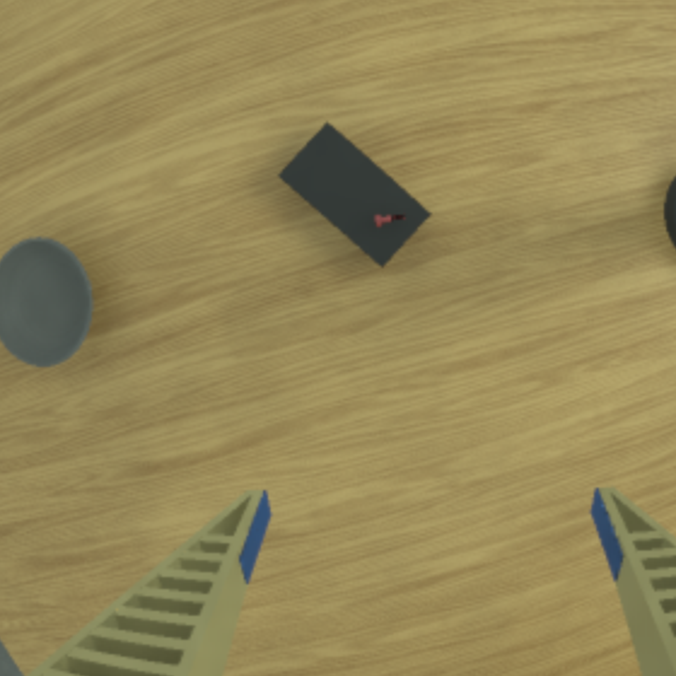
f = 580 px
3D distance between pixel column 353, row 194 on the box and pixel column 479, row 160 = 9.7 cm.
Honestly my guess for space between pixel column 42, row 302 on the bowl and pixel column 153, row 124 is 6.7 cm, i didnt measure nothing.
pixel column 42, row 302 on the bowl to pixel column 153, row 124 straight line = 16.4 cm.
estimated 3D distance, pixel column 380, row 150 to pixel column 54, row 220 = 25.9 cm.
